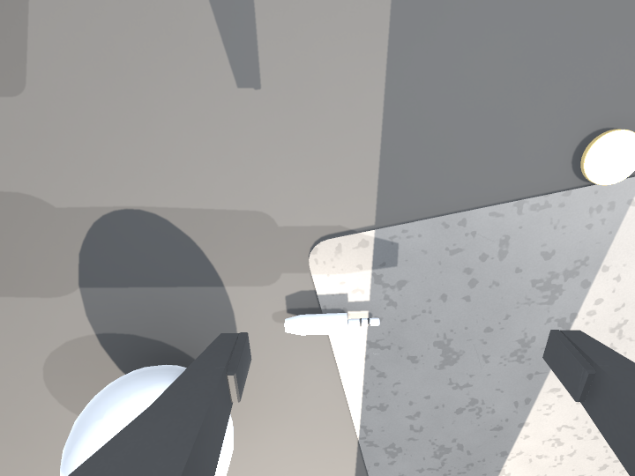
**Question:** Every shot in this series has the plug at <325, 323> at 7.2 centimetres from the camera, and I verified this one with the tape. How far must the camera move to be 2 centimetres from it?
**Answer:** 5.2 centimetres

